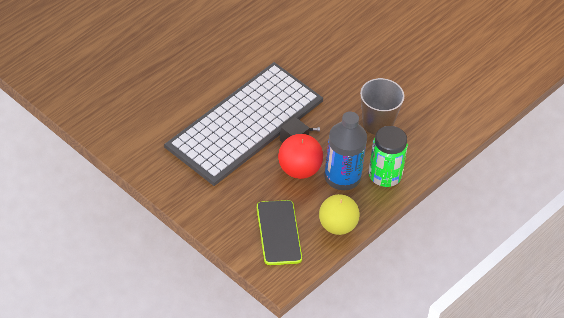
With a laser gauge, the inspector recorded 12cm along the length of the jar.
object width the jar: 6cm
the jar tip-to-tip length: 12cm
